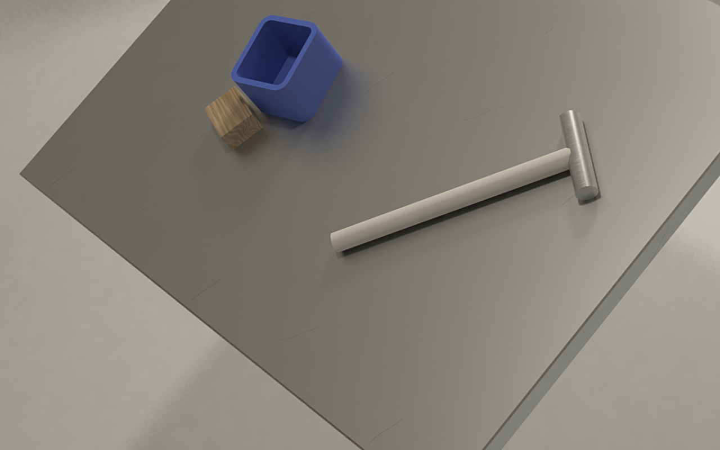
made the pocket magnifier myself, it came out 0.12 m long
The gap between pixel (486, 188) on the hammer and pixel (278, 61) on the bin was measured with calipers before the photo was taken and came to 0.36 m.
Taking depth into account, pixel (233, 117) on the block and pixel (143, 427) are 0.93 m apart.
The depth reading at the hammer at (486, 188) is 1.62 m.
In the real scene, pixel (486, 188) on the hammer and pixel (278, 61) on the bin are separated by 0.36 m, point to point.
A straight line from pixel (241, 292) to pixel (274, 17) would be 0.33 m long.
